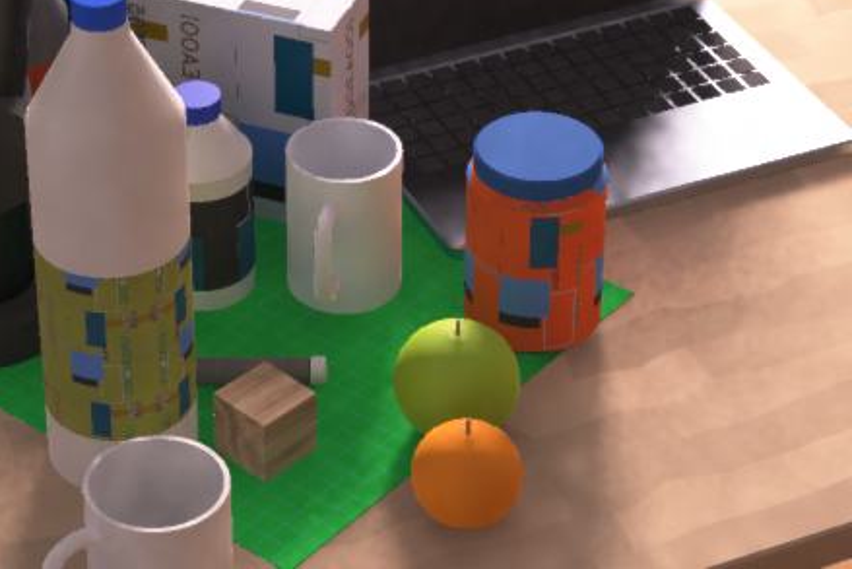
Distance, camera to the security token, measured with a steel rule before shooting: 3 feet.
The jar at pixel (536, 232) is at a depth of 6 feet.
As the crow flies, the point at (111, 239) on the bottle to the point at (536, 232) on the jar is 1 foot.
